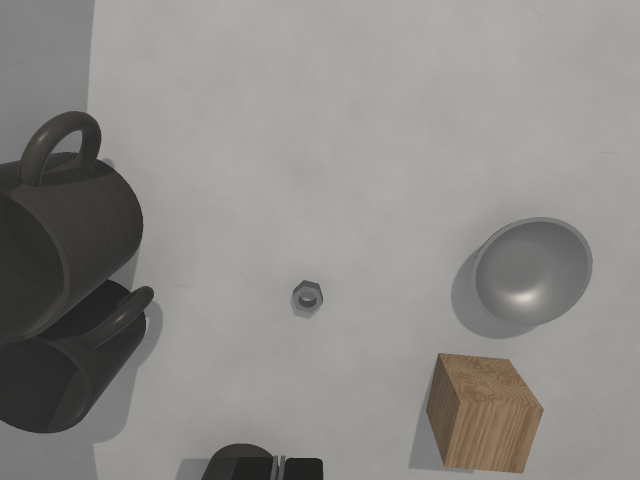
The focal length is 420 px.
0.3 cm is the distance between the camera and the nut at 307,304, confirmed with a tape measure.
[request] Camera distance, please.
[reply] Roughly 0.3 meters. The 0.3 cm figure must have the wrong number or unit.
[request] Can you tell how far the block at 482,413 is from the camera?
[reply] Approximately 0.269 meters
